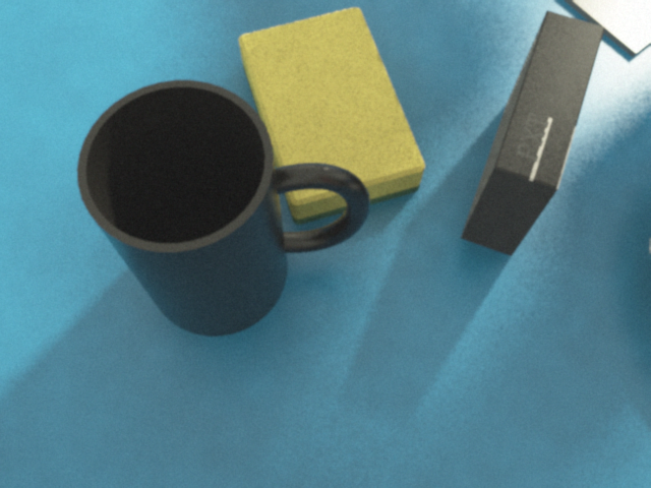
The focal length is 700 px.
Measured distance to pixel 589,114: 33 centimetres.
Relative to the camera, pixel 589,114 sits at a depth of 33 centimetres.
